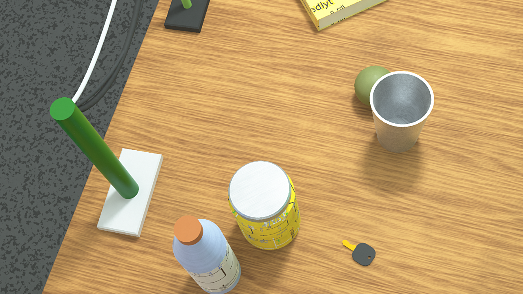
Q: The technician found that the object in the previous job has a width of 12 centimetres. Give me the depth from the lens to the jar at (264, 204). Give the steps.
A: Physical size ~ 7.9 cm
Edges: (232, 212), (296, 198)
Size in pixels = sqrt((296 - 232)**2 + (212 - 198)**2) = 66 px
Focal length ~ 700 px
Depth = focal length * physical size / size in pixels = 700 * 7.9 / 66 = 83.8 cm
